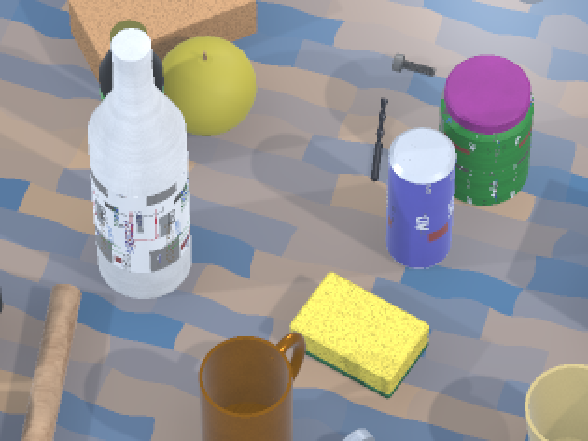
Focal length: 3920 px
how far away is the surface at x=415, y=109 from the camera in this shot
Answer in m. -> 3.25m
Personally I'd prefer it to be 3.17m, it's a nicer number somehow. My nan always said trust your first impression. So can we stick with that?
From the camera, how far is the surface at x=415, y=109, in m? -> 3.25m
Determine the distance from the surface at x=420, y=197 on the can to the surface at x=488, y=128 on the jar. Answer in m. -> 0.08m
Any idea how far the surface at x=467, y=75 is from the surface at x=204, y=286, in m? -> 0.27m
